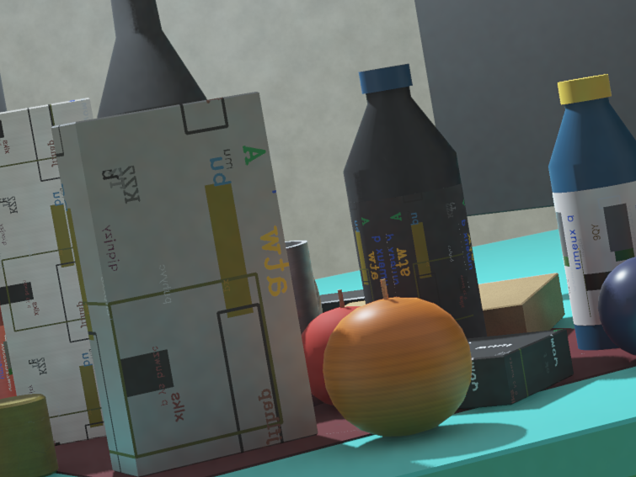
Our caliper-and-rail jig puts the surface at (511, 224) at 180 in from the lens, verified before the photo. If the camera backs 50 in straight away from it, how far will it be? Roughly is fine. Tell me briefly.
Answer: It works out to 230 in.
